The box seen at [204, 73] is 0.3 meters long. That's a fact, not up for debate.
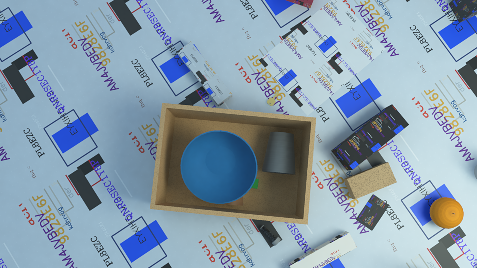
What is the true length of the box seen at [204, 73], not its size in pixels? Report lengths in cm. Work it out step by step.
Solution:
Physical span ≈ 30.0 cm (as stated)
No estimate is needed, so the answer is 30.0 cm.
